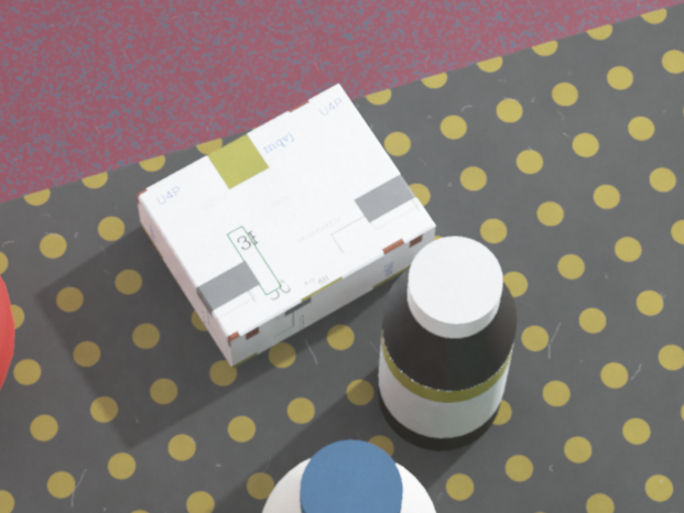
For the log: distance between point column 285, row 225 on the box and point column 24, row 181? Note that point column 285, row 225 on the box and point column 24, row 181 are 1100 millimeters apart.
You said it's 1100 millimeters.

